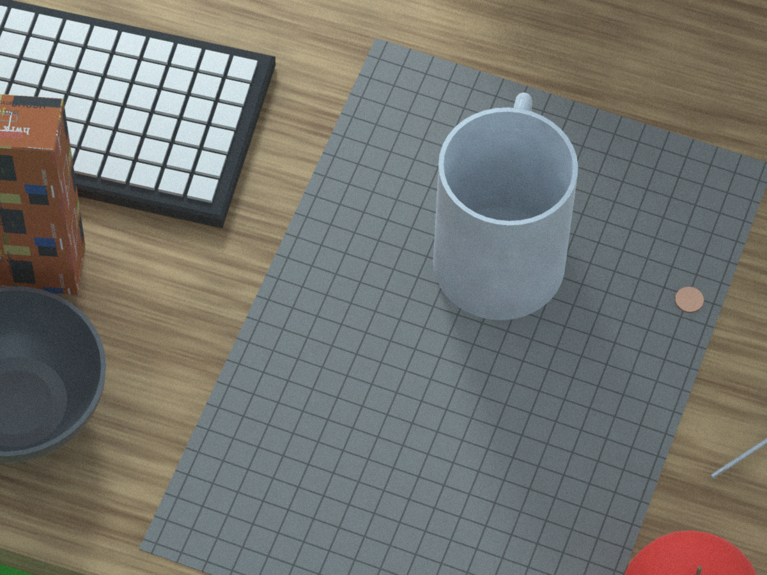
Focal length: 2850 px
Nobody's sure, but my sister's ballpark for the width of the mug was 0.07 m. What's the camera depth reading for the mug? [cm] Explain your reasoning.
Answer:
True span ≈ 8.1 cm
Edge pixels: (437, 202), (572, 209)
Span in pixels = √((572 − 437)² + (209 − 202)²) = 135 px
Depth = focal length × true span ÷ span in pixels = 2850 × 8.1 ÷ 135 = 171.0 cm
